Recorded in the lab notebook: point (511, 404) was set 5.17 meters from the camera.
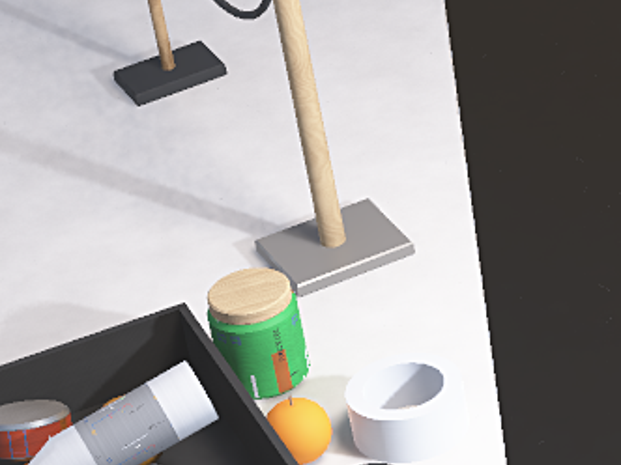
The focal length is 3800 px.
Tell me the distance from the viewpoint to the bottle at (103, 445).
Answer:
3.36 meters.
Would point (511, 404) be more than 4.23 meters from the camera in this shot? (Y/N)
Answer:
Y
